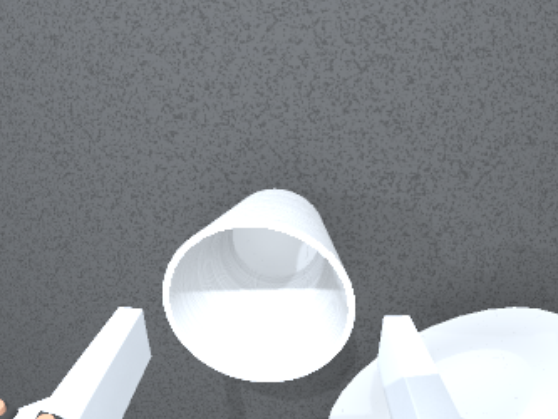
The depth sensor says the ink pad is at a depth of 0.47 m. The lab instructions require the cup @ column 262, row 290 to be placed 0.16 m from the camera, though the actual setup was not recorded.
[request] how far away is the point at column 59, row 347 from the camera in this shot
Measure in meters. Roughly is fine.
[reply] About 0.31 m from the camera.
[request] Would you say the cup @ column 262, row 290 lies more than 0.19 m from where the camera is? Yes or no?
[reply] Yes
